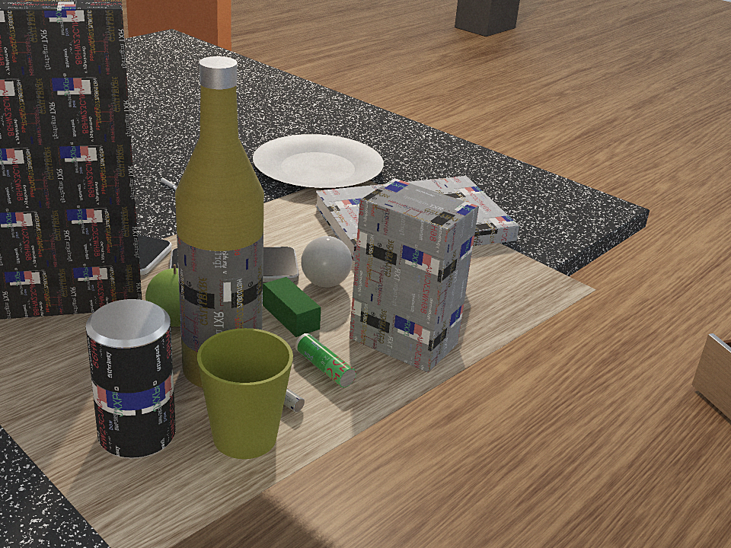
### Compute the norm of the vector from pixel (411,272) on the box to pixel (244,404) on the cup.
215 millimeters

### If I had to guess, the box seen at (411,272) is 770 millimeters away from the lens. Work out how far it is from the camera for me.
834 millimeters

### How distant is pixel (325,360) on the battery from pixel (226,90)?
279 millimeters

